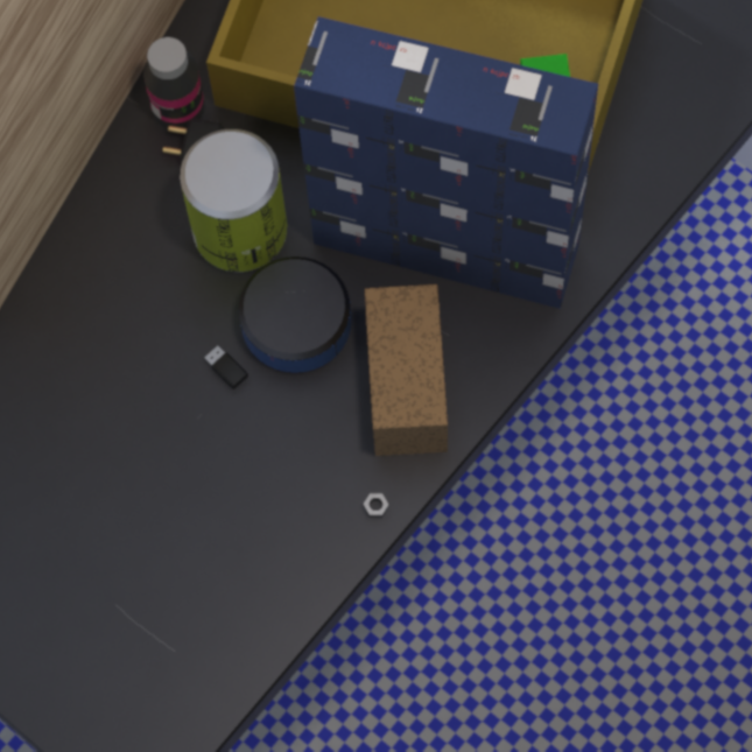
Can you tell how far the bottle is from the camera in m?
1.9 meters
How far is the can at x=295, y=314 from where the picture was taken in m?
1.85 meters
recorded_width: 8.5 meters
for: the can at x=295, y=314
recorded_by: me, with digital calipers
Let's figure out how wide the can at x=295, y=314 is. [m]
Roughly 0.08 meters. The 8.5 meters figure must have the wrong number or unit.
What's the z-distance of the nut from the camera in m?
1.82 meters
